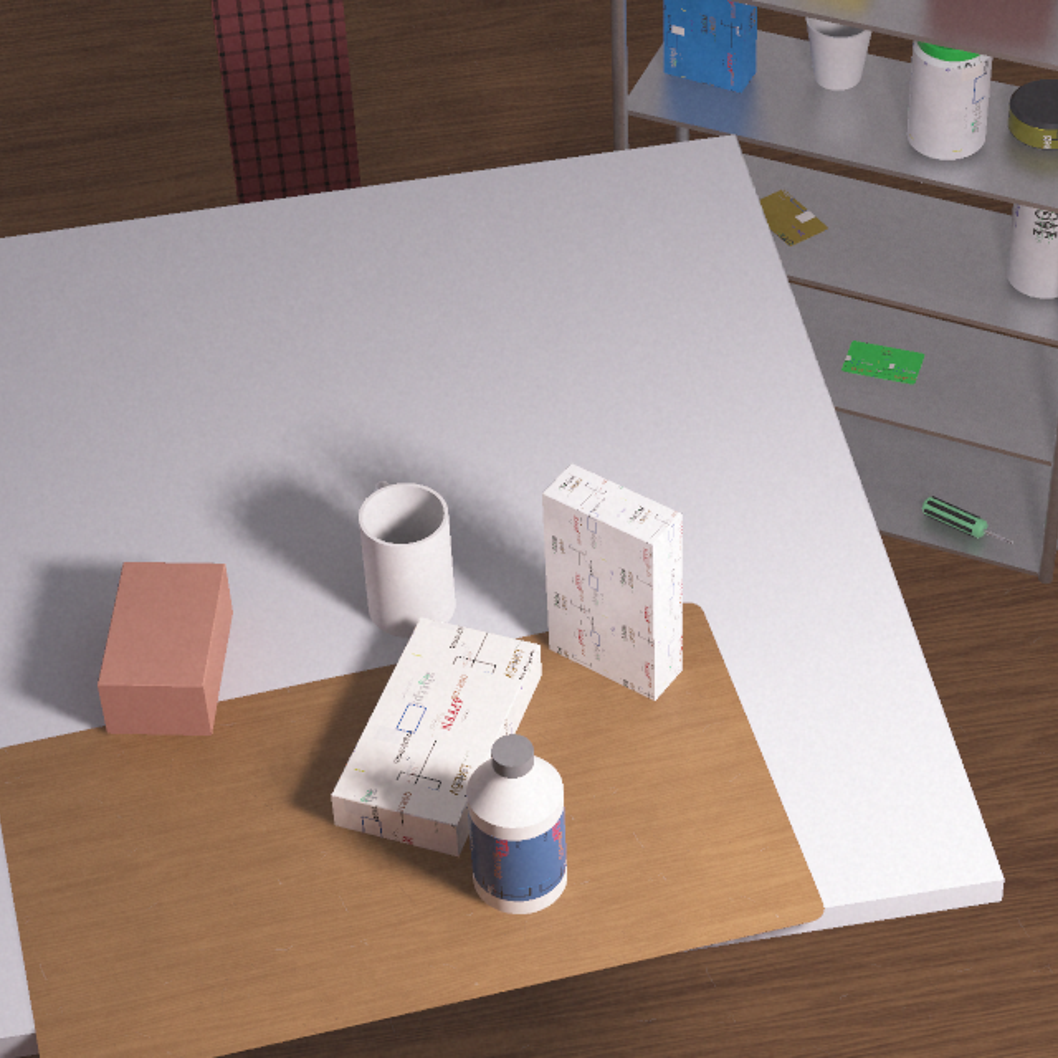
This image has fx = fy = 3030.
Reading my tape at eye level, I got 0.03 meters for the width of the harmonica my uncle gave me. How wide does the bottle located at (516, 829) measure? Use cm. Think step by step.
Depth ≈ 215.1 cm
Edge pixels: (470, 826), (564, 821)
Apparent size = √((564 - 470)² + (826 - 821)²) = 94 px
Actual size = depth · apparent size / focal length = 215.1 · 94 / 3030 = 6.7 cm
